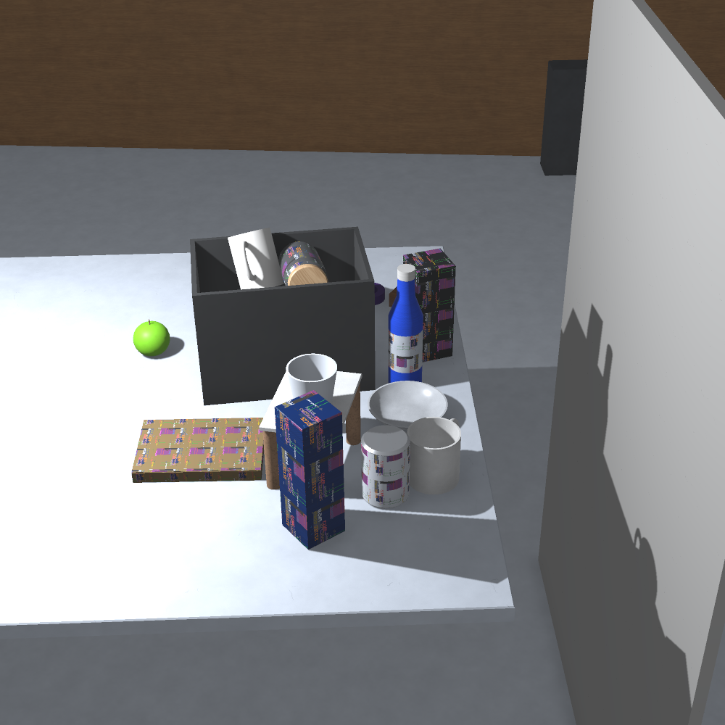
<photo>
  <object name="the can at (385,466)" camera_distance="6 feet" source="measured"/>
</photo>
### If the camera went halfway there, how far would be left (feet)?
3 feet

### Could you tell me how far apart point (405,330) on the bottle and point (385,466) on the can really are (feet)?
1 foot

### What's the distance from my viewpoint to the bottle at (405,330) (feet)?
7 feet

